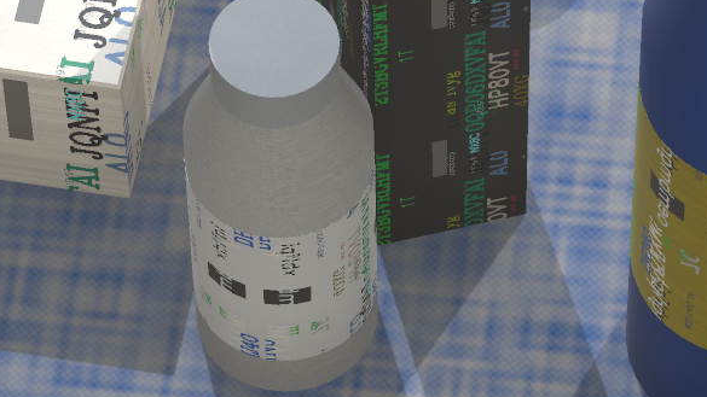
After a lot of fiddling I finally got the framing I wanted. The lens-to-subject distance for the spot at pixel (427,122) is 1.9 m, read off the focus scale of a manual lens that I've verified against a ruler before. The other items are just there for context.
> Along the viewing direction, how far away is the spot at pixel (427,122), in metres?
The answer is 1.9 m.
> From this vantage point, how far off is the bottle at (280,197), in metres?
It's 1.83 m away.
